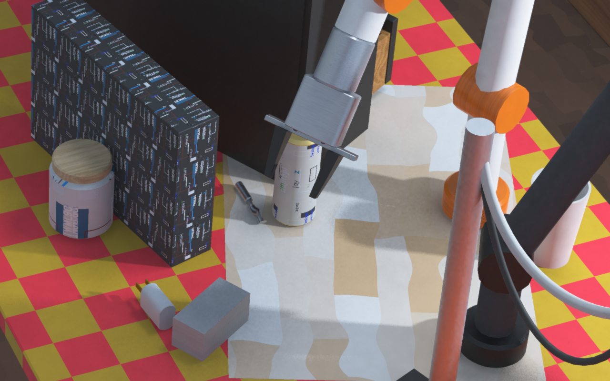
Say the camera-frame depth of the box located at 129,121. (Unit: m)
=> 2.93
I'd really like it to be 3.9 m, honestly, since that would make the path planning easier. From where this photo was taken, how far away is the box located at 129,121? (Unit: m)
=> 2.93
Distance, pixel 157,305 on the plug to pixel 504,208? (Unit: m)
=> 0.47
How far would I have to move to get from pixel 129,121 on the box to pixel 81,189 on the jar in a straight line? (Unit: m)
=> 0.1
